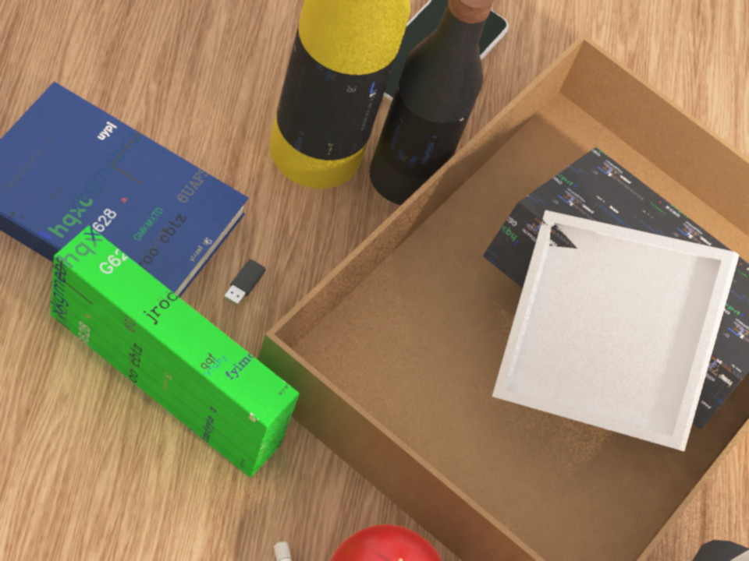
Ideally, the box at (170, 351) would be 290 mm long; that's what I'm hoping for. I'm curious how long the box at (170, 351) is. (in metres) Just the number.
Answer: 0.206
